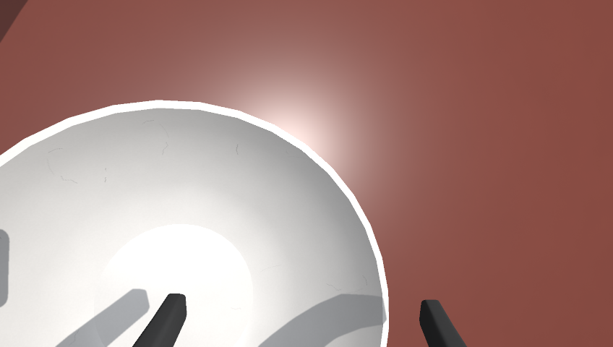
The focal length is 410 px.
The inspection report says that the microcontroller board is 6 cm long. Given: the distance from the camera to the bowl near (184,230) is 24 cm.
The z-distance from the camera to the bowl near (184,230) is 24 cm.
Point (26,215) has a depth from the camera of 19 cm.
